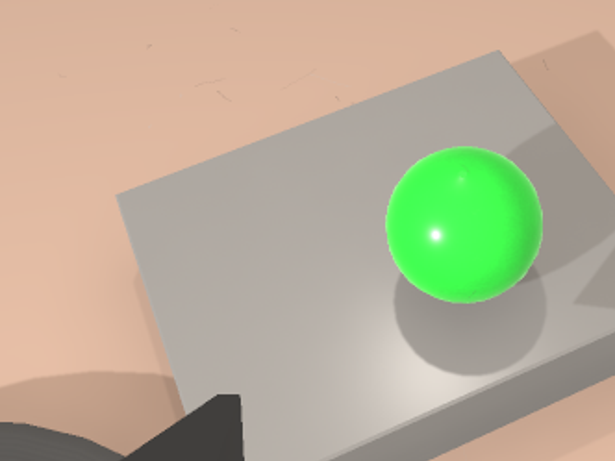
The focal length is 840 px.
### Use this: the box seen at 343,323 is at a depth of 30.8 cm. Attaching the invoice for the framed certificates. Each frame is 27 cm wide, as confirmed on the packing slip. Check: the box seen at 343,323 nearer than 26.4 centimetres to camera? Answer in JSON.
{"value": false}

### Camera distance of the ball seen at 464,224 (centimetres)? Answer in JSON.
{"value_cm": 26.4}

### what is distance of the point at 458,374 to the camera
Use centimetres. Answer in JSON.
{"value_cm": 28.7}

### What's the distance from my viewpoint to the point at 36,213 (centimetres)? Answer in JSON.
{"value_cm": 42.4}

